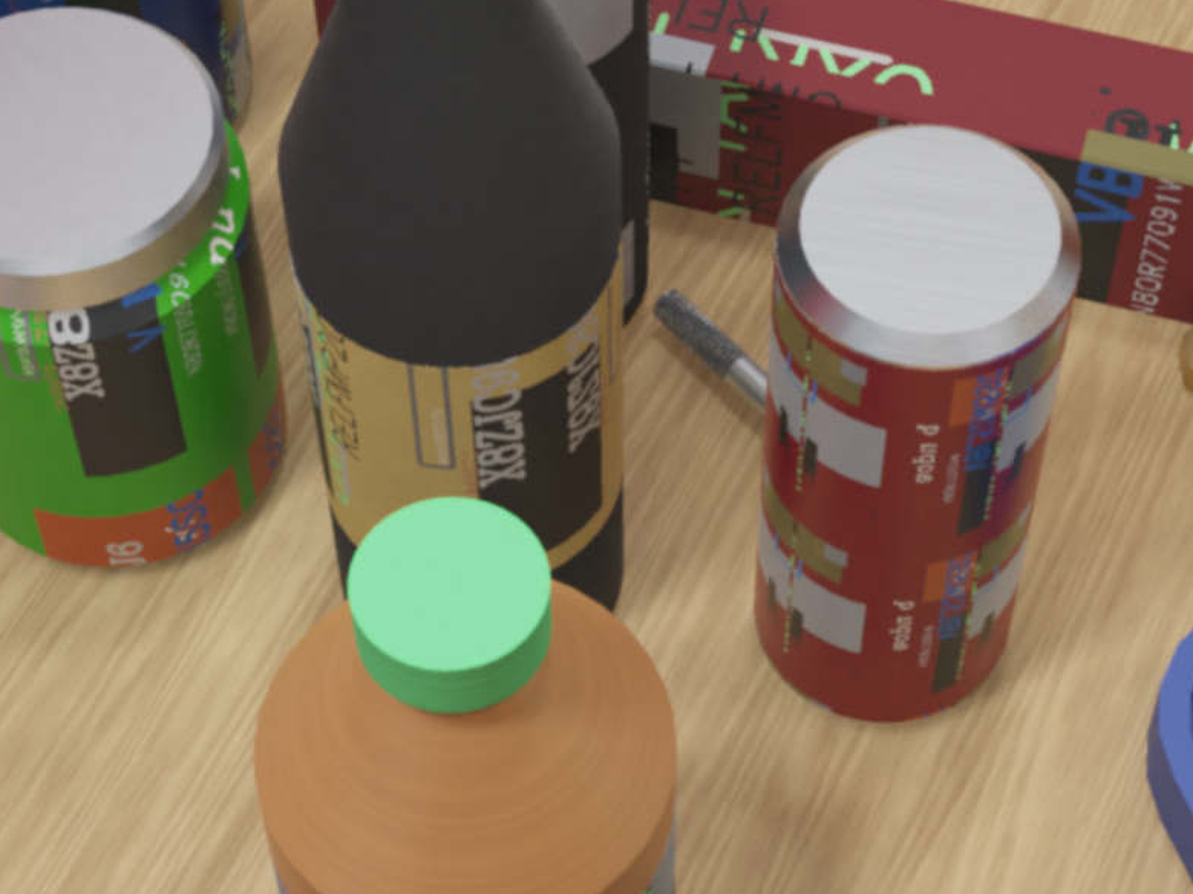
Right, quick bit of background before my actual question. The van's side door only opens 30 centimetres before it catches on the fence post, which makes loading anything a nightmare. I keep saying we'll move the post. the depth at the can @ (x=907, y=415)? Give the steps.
Physical size ≈ 5.2 cm
Endpoints: (764, 414), (1047, 435)
Apparent size = √((1047 − 764)² + (435 − 414)²) = 284 px
Focal length ≈ 3130 px
Depth = focal length × physical size ÷ apparent size = 3130 × 5.2 ÷ 284 = 57.3 cm
